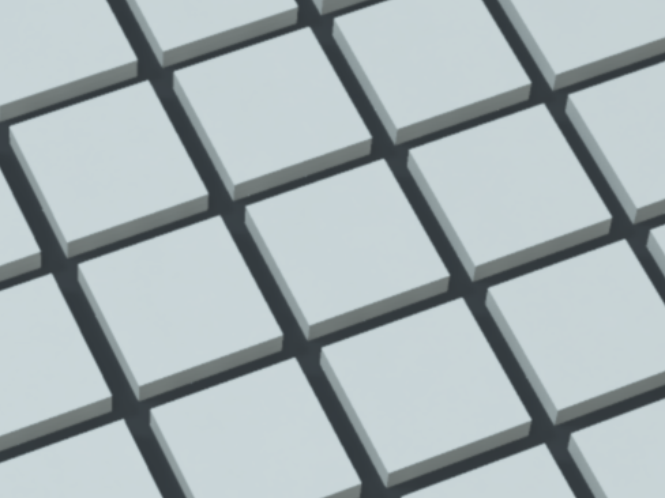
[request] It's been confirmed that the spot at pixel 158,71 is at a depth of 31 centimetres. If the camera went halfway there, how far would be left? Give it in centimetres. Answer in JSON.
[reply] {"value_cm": 15.5}
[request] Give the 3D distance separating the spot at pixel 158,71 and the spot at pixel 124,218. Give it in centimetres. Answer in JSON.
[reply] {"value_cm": 1.7}
